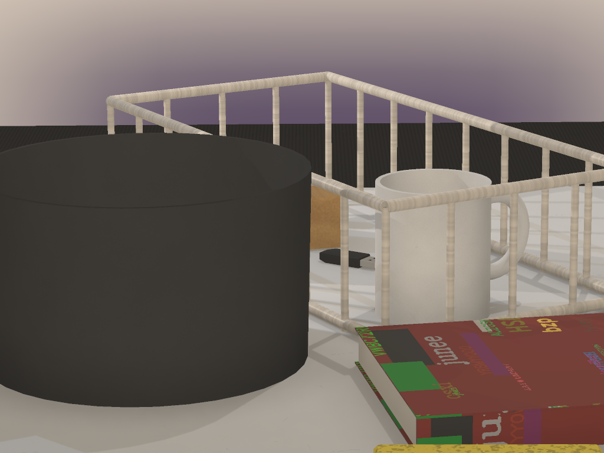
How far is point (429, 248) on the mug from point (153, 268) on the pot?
0.7 ft
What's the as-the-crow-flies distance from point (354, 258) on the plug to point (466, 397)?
1.1 ft
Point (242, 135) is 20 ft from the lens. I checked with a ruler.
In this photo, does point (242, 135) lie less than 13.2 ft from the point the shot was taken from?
no
